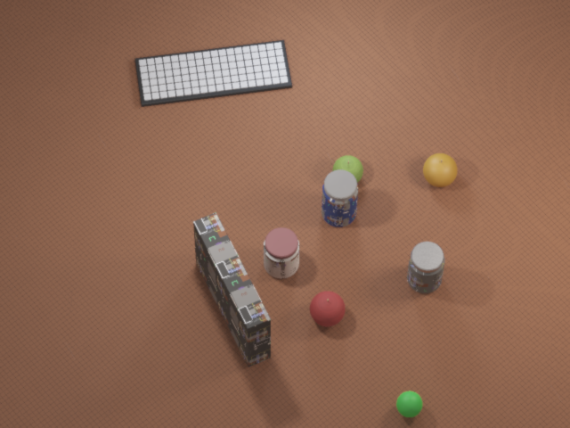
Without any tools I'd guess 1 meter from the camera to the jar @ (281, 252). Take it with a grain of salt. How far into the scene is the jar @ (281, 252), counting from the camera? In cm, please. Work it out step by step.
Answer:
Real size ≈ 7.7 cm
Edges: (264, 252), (298, 252)
Apparent size = 298 - 264 = 34 px
Focal length ≈ 2160 px
Depth = focal length * real size / apparent size = 2160 * 7.7 / 34 = 489.2 cm
